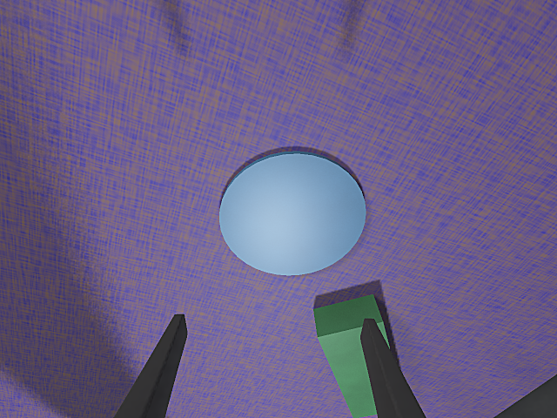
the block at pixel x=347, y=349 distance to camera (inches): 10
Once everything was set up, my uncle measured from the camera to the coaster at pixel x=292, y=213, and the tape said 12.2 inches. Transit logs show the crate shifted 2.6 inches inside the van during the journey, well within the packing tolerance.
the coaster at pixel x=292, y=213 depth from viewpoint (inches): 12.2
